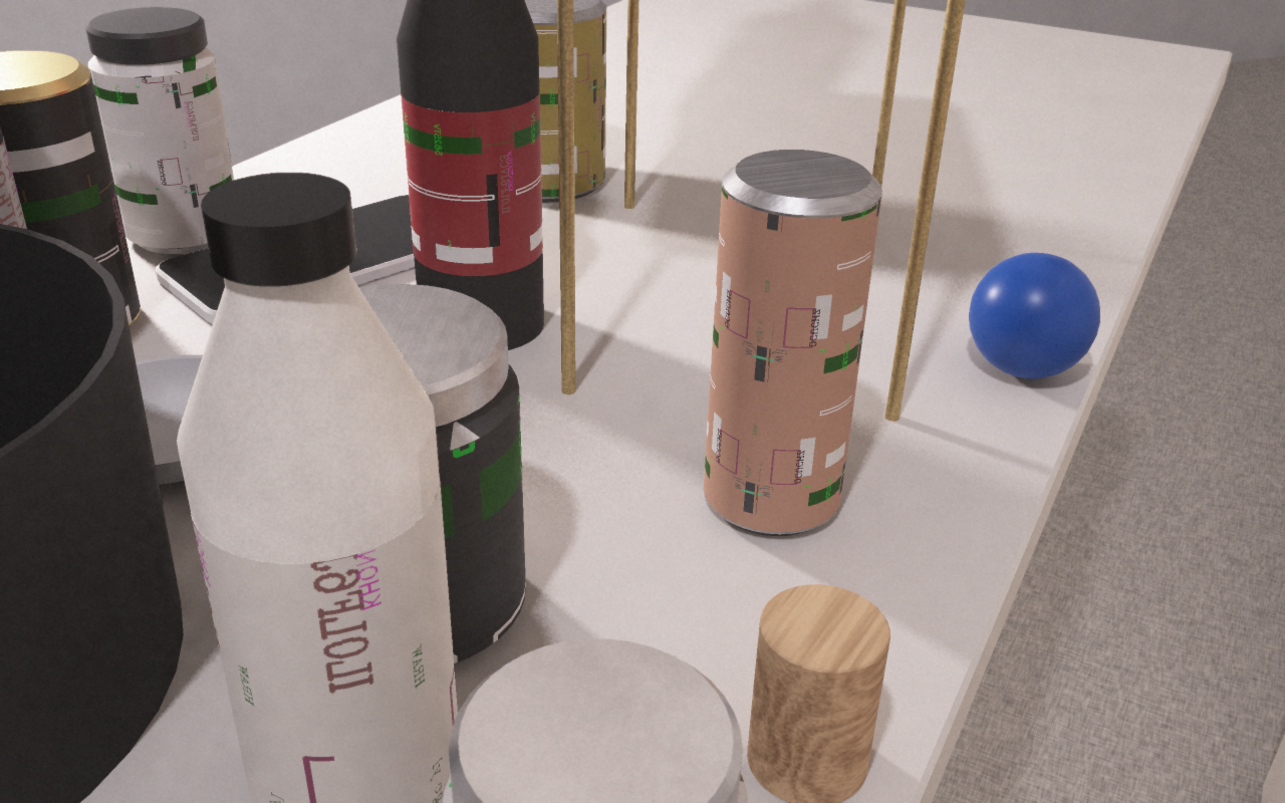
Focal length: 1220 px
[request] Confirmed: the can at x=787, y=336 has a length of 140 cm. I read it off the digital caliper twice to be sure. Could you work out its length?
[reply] It looks closer to 139mm, so I'd double-check that 140 cm.
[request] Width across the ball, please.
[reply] Roughly 55mm
